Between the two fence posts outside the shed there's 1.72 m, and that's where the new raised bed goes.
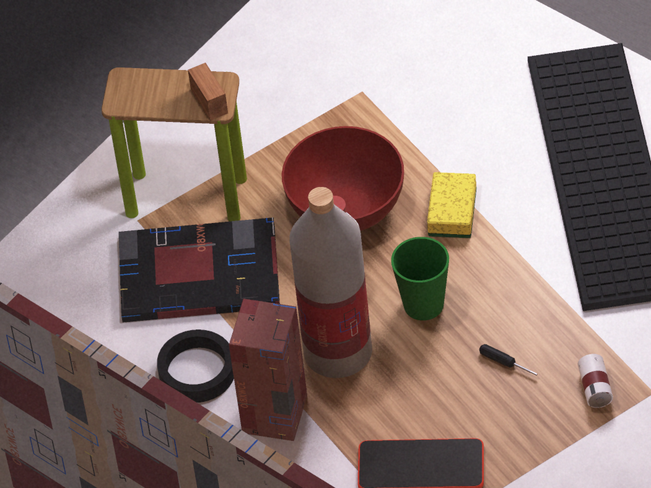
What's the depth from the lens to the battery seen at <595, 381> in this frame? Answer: The battery seen at <595, 381> is at a depth of 4.57 m.
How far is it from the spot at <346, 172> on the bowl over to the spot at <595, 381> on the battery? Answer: Going straight from the spot at <346, 172> on the bowl to the spot at <595, 381> on the battery covers 0.49 m.
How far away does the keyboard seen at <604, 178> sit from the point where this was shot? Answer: The range from the camera to the keyboard seen at <604, 178> is 4.79 m.
